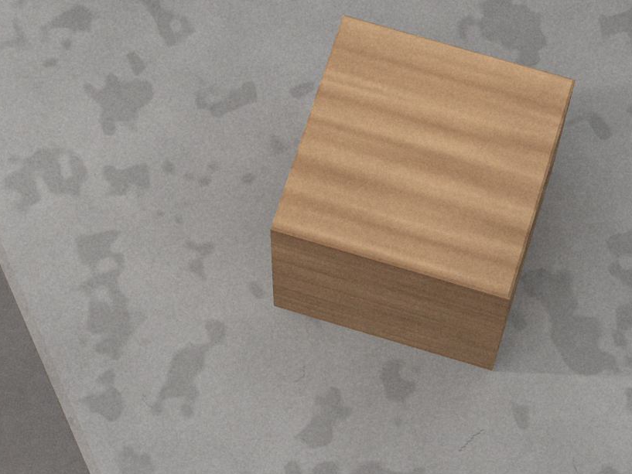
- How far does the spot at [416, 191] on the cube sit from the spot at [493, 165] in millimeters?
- 15 millimetres
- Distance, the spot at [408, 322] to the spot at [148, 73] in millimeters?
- 83 millimetres
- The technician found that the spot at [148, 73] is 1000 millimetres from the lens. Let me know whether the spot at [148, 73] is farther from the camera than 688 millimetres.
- yes
